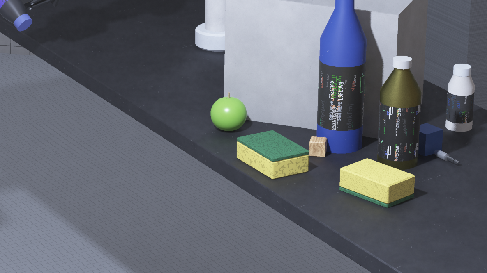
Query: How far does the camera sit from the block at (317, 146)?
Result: 3.25 meters.
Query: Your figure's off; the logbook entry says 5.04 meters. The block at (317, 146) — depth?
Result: 5.04 meters.
